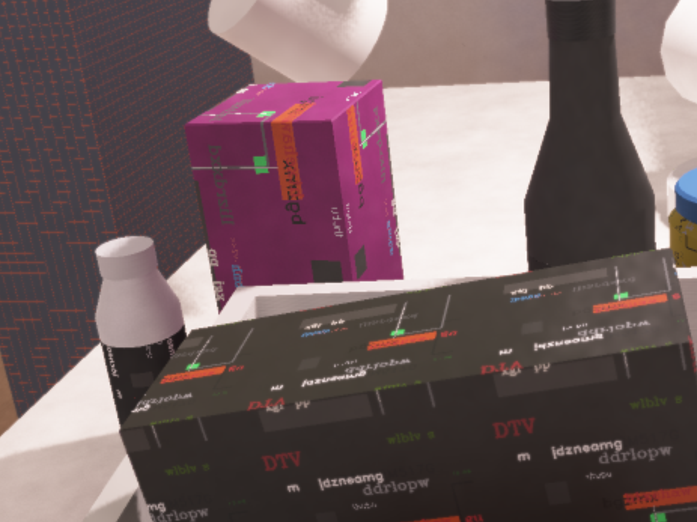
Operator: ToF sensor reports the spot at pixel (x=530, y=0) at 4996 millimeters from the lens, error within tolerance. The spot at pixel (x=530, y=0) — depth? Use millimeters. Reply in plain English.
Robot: The camera is 4996 millimeters from the spot at pixel (x=530, y=0).
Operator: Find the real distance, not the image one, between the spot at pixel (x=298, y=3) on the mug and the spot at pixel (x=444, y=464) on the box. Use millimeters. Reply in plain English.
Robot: Straight line: 619 millimeters.
